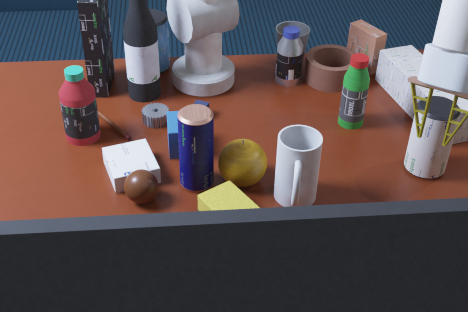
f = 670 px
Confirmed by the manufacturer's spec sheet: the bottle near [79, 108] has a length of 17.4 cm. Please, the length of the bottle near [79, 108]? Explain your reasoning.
Real span = 17.4 cm (from the question)
No estimate is needed, so the answer is 17.4 cm.
